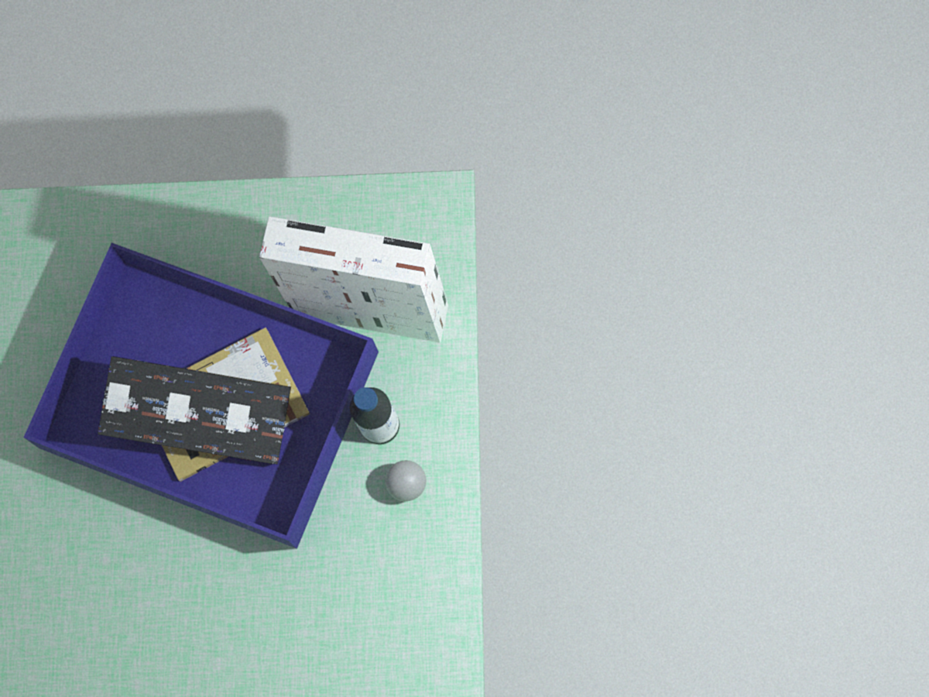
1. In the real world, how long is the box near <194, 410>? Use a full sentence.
The overall length of the box near <194, 410> works out to 0.25 m.
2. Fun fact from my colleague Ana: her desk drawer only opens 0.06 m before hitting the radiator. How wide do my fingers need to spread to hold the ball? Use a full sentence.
For the ball, the width is 0.05 m.
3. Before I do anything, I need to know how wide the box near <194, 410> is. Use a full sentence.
The box near <194, 410> measures 0.11 m across.
